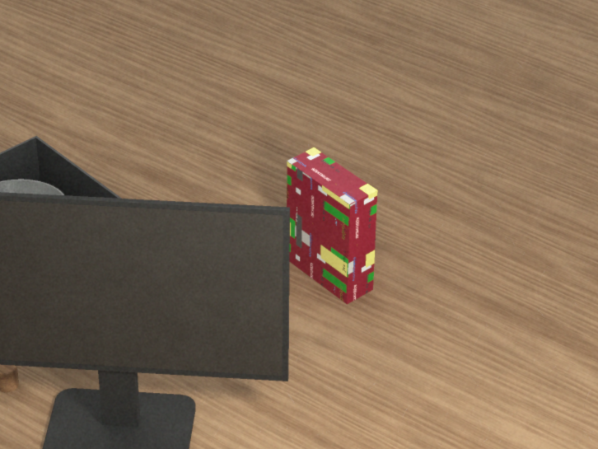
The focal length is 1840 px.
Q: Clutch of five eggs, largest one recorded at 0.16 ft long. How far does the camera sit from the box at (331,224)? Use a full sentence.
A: Relative to the camera, the box at (331,224) sits at a depth of 9.8 ft.
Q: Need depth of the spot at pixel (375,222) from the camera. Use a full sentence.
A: The spot at pixel (375,222) is at a depth of 9.8 ft.
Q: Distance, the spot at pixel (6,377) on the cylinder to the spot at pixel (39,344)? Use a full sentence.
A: As the crow flies, the spot at pixel (6,377) on the cylinder to the spot at pixel (39,344) is 0.6 ft.
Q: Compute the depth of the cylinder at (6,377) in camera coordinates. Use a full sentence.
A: Seen from the camera, the cylinder at (6,377) lies at a depth of 9.4 ft.
